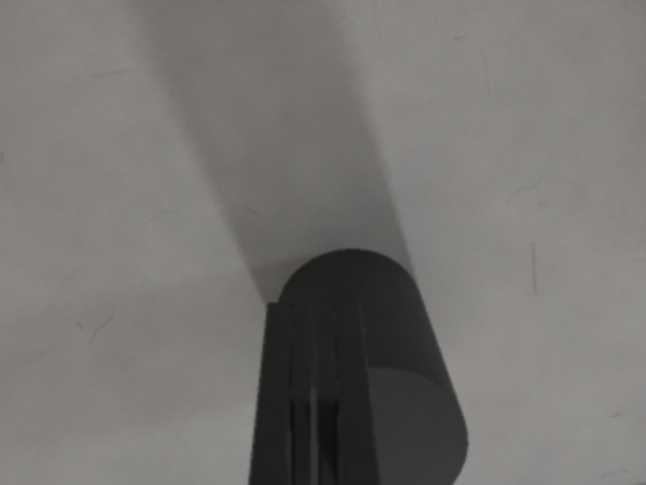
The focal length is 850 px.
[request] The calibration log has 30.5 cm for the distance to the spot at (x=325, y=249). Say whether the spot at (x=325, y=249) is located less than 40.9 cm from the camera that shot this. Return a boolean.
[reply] true
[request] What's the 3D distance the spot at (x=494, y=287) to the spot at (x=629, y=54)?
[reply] ~9.5 cm
